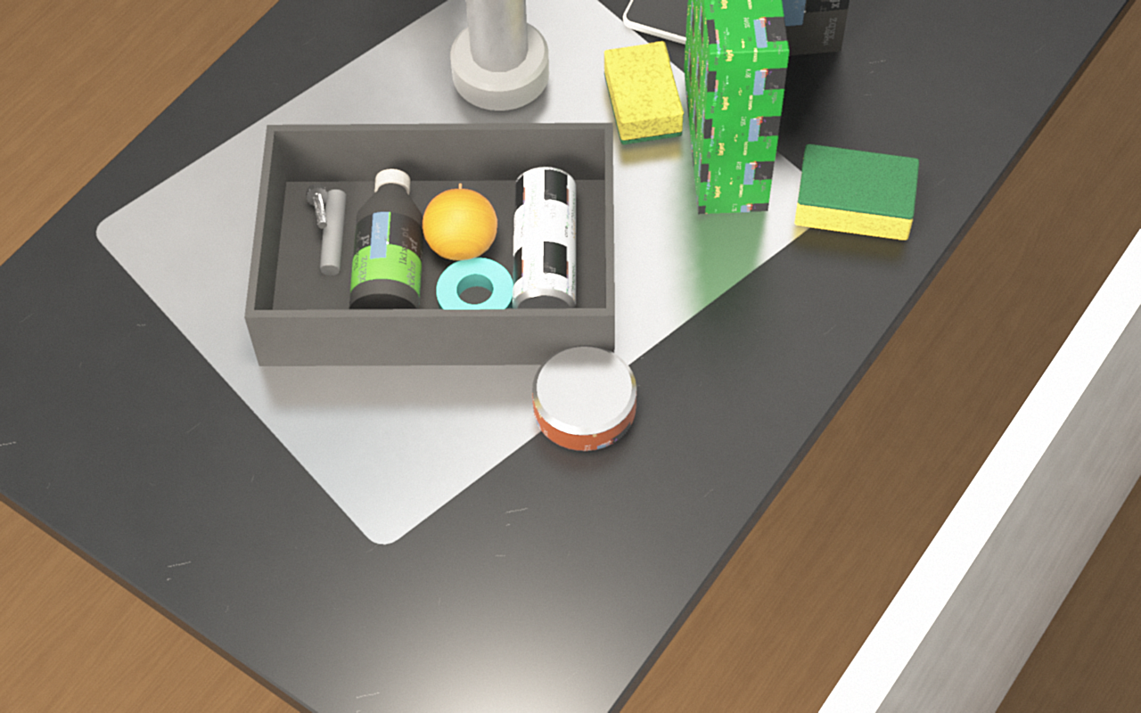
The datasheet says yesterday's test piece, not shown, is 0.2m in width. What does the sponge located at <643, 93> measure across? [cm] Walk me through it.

Distance from the camera ≈ 165.7 cm
Opposite edges: (611, 100), (676, 84)
Span in pixels = √((676 − 611)² + (100 − 84)²) = 67 px
Focal length ≈ 1840 px
Physical span = distance from the camera × span in pixels / focal length = 165.7 × 67 / 1840 = 6.0 cm
